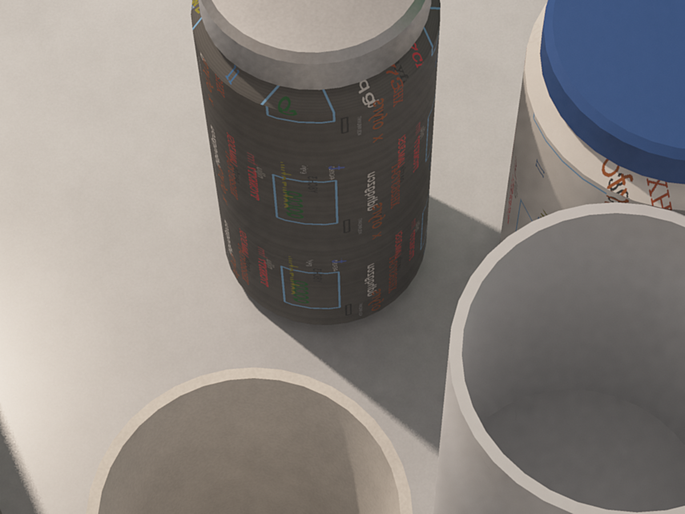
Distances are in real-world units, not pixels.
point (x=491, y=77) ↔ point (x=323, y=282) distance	11.5 cm
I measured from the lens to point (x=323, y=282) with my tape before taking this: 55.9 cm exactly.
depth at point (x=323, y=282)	55.9 cm
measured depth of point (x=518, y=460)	56.5 cm
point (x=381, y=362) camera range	58.6 cm
